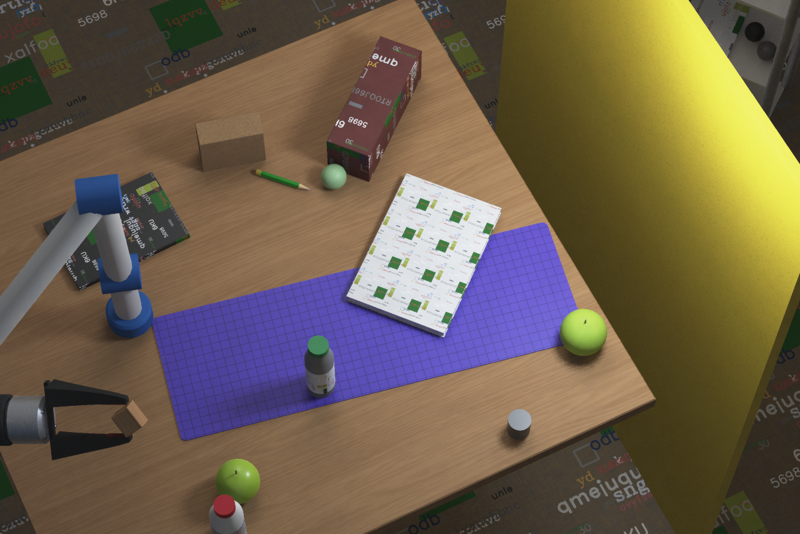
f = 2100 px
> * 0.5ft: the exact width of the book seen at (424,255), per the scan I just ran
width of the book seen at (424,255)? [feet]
0.5ft
